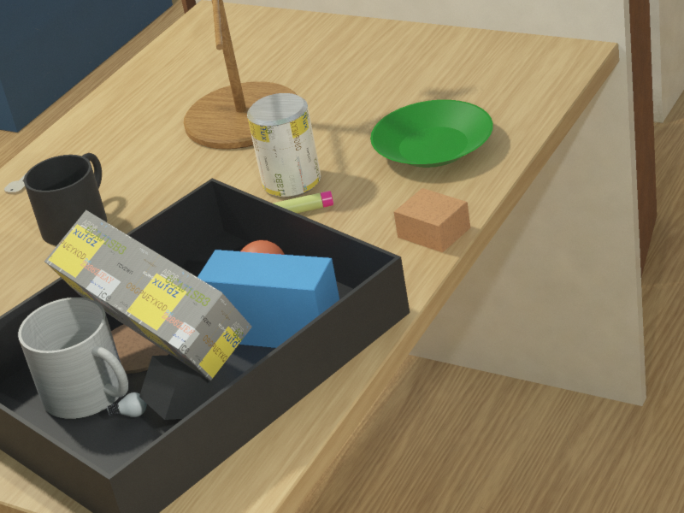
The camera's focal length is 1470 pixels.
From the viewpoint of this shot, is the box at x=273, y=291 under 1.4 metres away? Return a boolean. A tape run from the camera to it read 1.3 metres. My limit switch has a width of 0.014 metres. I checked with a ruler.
true
